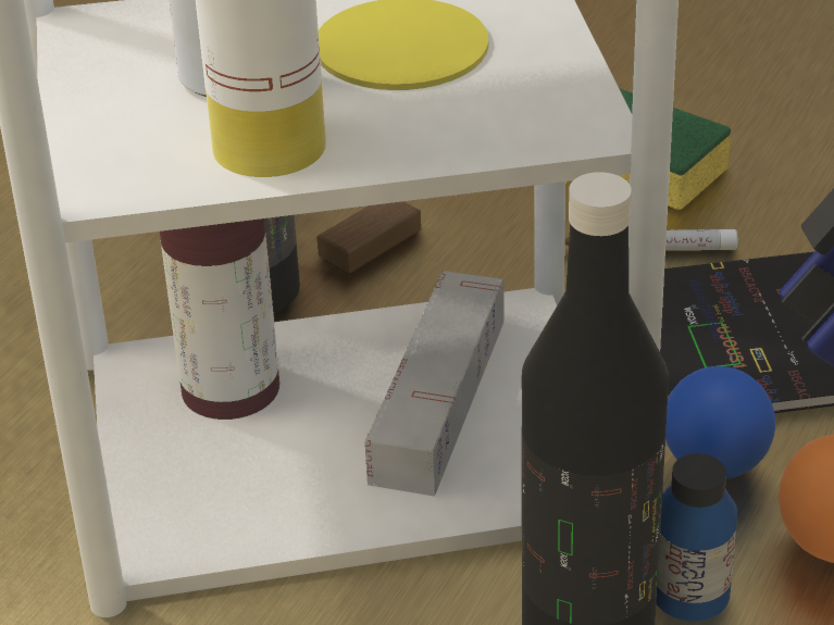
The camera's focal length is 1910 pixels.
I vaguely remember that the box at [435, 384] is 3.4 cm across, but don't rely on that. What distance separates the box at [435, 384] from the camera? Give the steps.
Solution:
Real size ~ 5.2 cm
Edge pixels: (398, 367), (473, 397)
Size in the image = sqrt((473 - 398)**2 + (397 - 367)**2) = 81 px
Distance from the camera = focal length * real size / size in the image = 1910 * 5.2 / 81 = 122.6 cm
